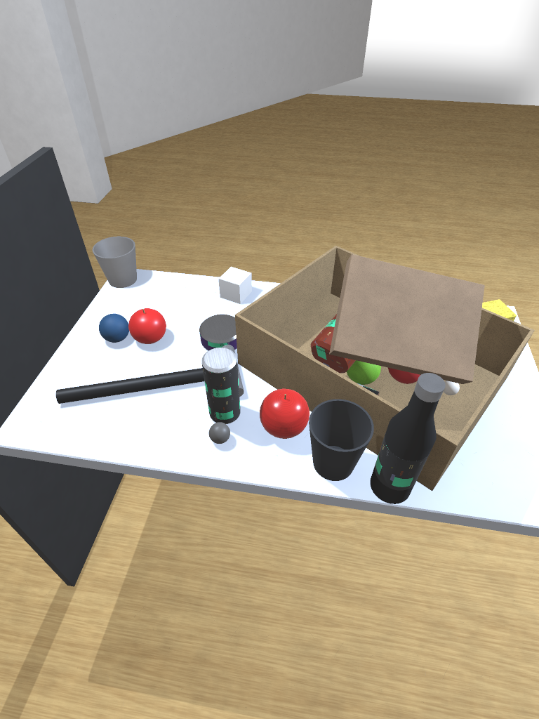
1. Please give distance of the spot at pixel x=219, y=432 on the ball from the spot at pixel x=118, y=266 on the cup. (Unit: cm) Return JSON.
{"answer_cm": 48.4}
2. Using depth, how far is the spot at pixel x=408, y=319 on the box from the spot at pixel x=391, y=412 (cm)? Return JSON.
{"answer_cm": 15.4}
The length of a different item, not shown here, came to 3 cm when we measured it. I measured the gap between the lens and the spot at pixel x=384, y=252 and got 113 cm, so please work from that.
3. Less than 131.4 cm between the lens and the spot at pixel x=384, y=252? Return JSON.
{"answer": true}
